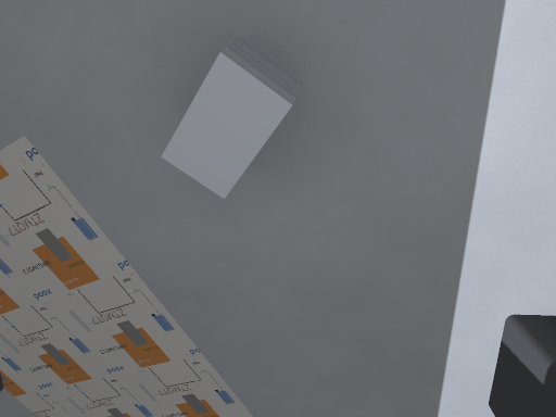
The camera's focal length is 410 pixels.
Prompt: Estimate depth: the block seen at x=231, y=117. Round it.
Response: Looks like 16 cm.

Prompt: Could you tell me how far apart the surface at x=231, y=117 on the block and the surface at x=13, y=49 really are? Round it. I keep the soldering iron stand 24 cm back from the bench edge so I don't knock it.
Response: About 12 cm.

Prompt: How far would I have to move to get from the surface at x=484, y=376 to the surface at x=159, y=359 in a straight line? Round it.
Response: ~22 cm

